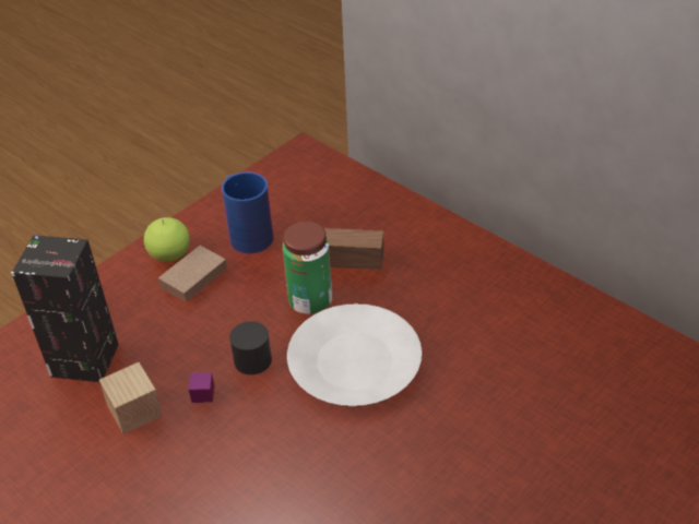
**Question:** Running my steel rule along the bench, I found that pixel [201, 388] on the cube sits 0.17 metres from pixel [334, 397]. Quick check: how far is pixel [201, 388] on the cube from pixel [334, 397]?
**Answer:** 0.17 metres.

